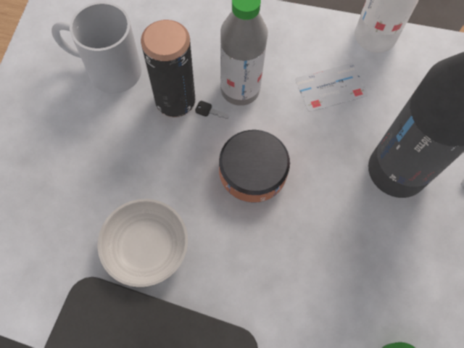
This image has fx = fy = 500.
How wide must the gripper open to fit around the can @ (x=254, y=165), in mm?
83

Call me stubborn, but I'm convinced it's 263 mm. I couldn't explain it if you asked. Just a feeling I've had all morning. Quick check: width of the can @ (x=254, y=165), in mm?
83

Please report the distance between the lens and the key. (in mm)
649

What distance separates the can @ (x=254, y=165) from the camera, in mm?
587

